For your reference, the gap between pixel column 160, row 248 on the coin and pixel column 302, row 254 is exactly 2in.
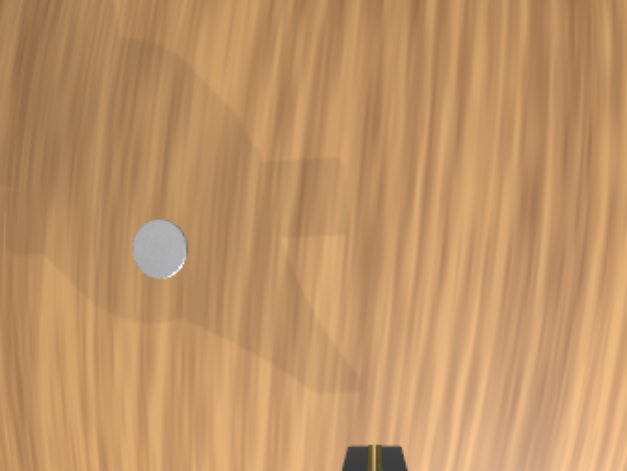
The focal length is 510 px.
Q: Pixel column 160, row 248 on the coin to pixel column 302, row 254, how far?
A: 2in
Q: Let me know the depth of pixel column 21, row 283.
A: ~7.3in
